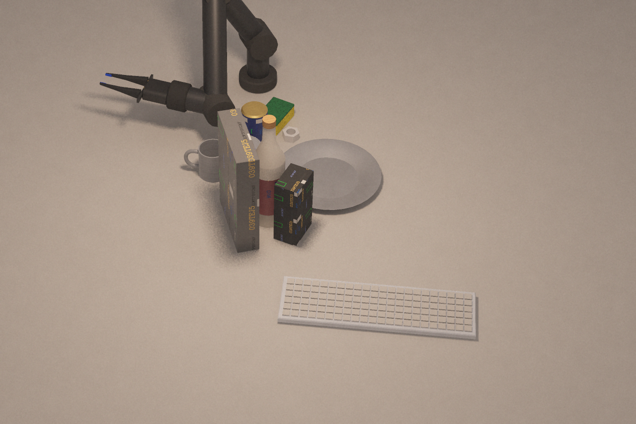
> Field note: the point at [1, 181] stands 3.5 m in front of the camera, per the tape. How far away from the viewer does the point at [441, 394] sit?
3.01 m
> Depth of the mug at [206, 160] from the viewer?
3.48 m
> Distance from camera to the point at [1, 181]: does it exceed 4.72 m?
no
